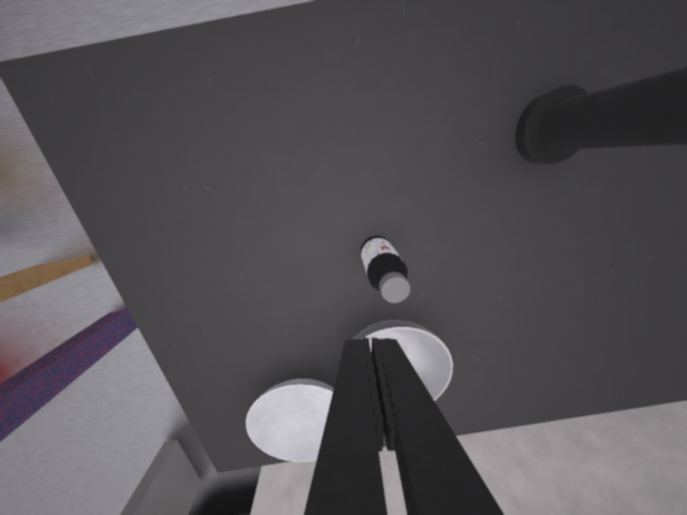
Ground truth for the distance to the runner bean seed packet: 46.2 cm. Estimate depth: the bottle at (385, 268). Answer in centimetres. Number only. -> 27.5
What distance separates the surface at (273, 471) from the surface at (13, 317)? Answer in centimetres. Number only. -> 170.7
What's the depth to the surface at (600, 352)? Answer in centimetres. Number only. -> 46.9
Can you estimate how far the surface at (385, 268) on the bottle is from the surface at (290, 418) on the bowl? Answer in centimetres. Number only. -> 40.2
